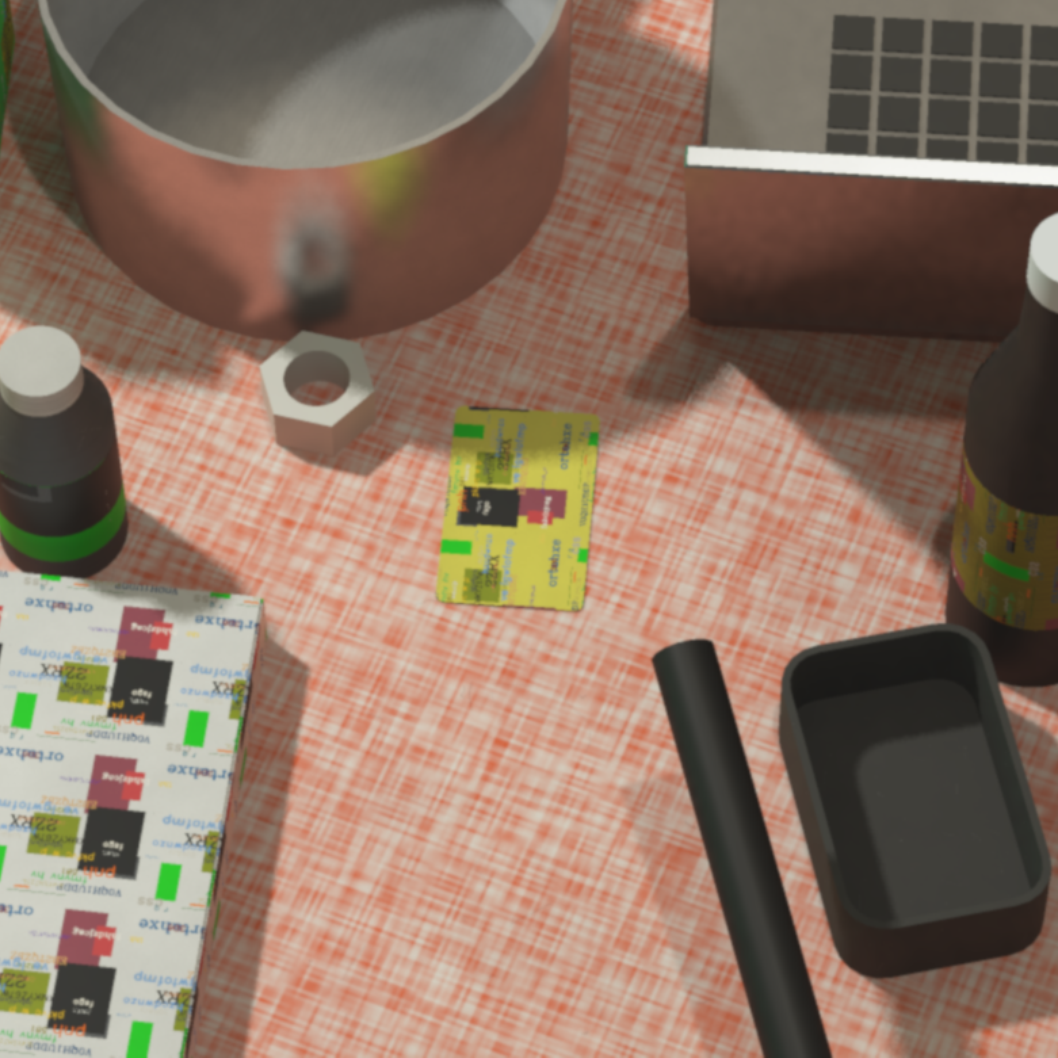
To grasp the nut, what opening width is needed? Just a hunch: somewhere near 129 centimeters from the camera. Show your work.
Distance from the camera: about 198.2 cm
Opposite edges: (266, 408), (369, 378)
Size in pixels = sqrt((369 - 266)^2 + (408 - 378)^2) = 107 px
Focal length: about 5360 px
Real size = distance from the camera * size in pixels / focal length = 198.2 * 107 / 5360 = 4.0 cm
